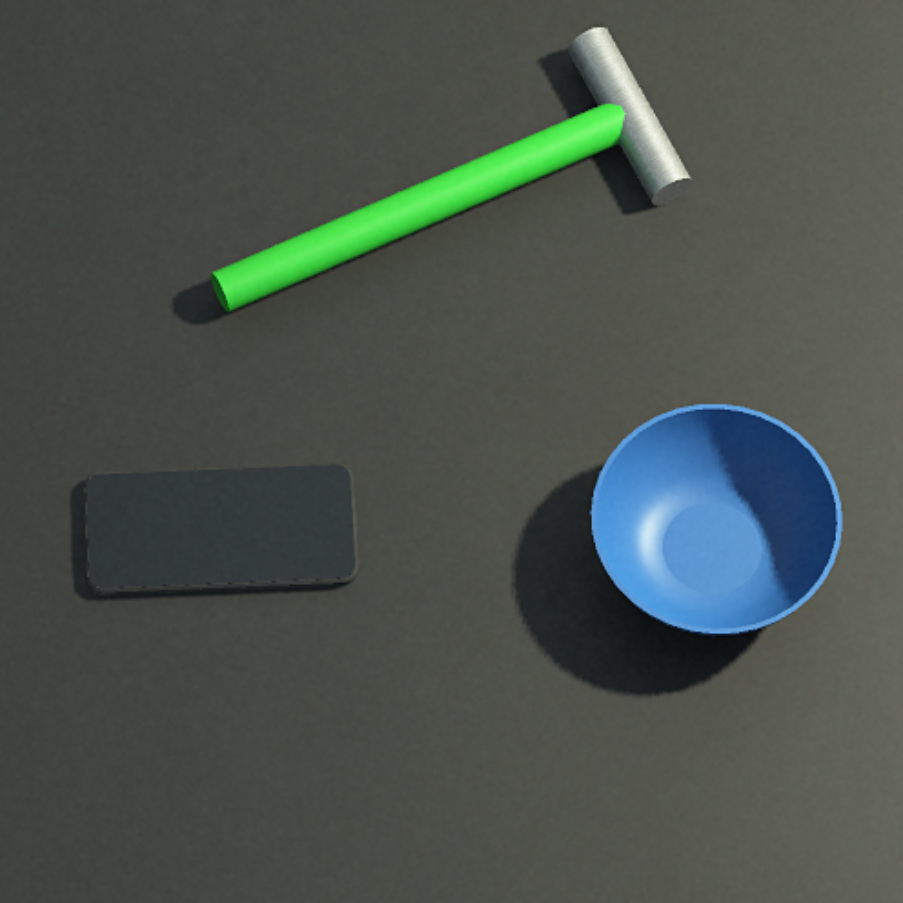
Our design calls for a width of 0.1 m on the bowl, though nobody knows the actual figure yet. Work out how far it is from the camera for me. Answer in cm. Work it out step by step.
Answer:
True span ≈ 14.2 cm
Endpoints: (592, 519), (842, 519)
Span in pixels = 842 − 592 = 250 px
Focal length ≈ 6800 px
Distance = focal length × true span ÷ span in pixels = 6800 × 14.2 ÷ 250 = 386.2 cm
